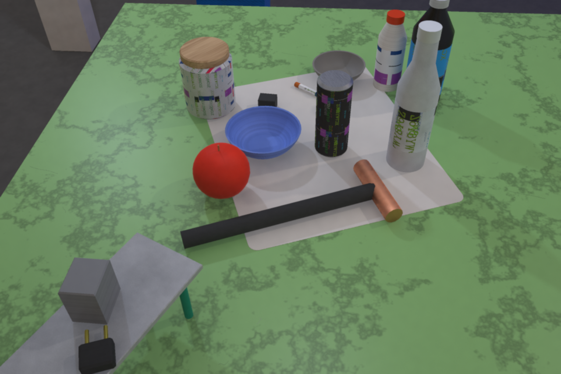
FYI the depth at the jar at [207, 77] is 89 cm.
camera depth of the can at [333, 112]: 81 cm.
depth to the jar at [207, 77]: 89 cm.
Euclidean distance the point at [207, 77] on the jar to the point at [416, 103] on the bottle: 34 cm.
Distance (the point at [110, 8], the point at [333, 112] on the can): 273 cm.
